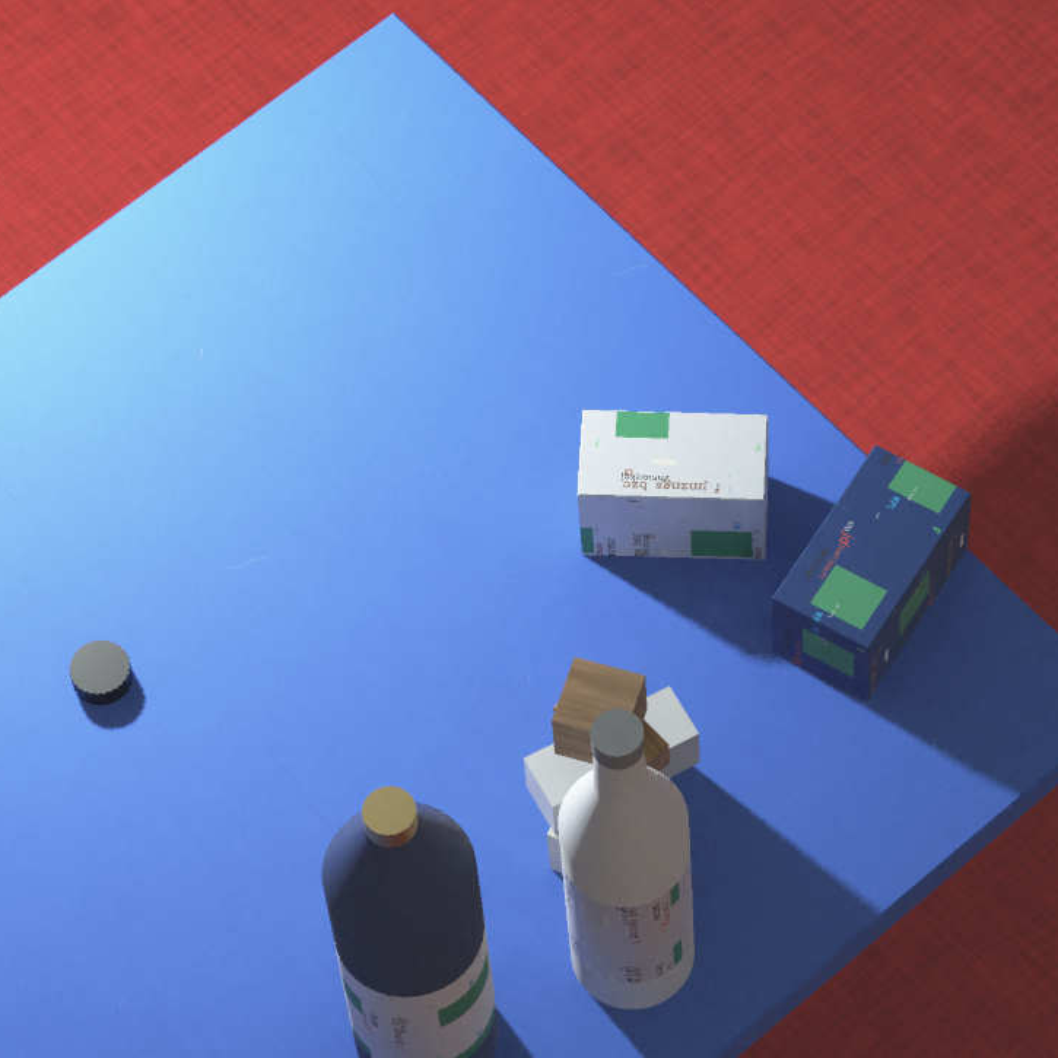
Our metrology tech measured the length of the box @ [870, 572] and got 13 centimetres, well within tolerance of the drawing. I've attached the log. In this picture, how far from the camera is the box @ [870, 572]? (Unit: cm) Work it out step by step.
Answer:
True size ~ 13.0 cm, as given
Opposite edges: (807, 669), (934, 474)
Size in pixels = sqrt((934 - 807)**2 + (669 - 474)**2) = 233 px
Focal length ~ 4720 px
Distance from the camera = focal length * true size / size in pixels = 4720 * 13.0 / 233 = 263.3 cm
